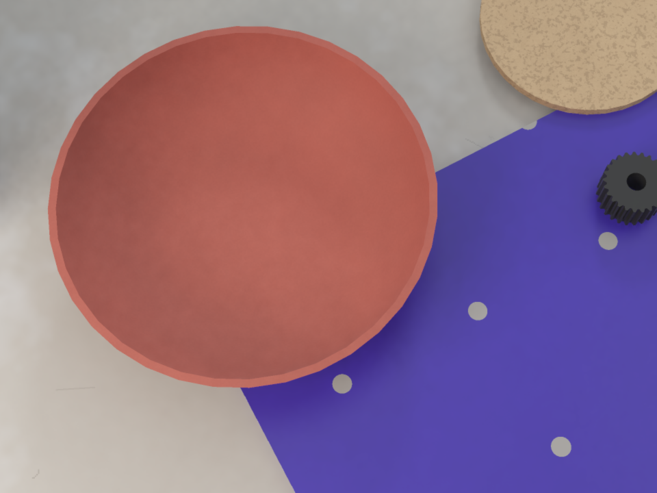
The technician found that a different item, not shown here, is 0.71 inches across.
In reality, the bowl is 5.7 inches wide.
